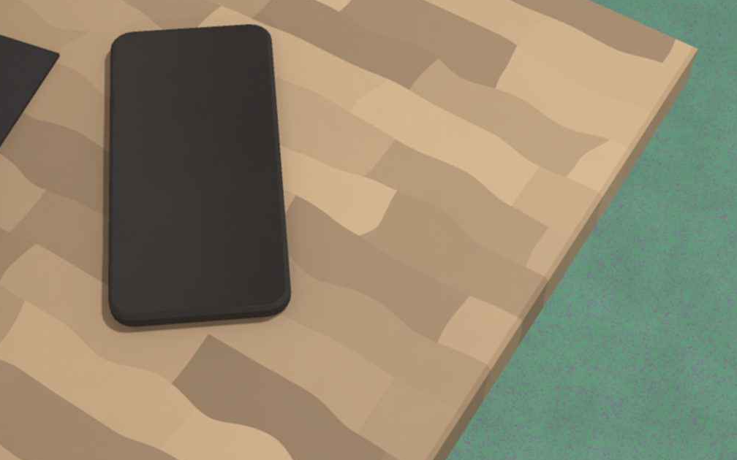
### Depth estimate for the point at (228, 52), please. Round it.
Roughly 0.6 m.

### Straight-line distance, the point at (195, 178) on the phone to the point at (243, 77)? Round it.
Roughly 0.06 m in a straight line.

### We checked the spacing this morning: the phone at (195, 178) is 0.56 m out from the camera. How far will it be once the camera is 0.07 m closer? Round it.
It works out to 0.49 m.

